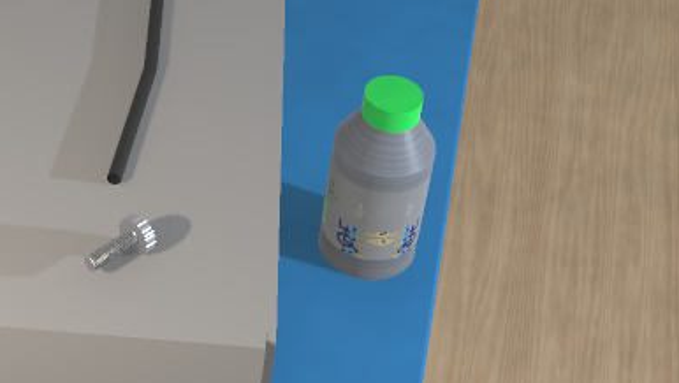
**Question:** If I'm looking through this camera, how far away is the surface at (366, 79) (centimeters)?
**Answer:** 106.8

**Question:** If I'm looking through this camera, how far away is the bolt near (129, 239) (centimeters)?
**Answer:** 60.8

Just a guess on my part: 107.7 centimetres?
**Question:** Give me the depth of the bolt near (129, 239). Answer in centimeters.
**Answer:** 60.8

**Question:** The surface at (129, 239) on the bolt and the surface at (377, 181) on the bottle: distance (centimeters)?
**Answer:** 30.1

